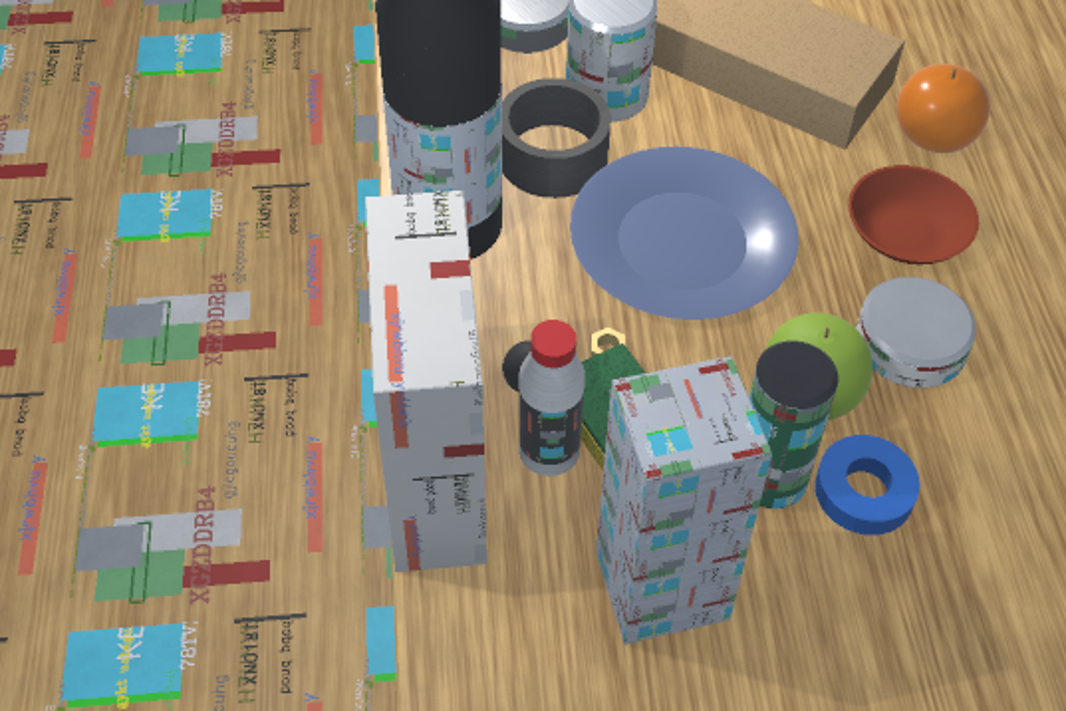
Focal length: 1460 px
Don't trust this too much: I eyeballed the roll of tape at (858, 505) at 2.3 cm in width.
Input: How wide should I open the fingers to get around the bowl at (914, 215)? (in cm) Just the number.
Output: 10.1
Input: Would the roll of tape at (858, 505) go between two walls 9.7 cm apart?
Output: yes
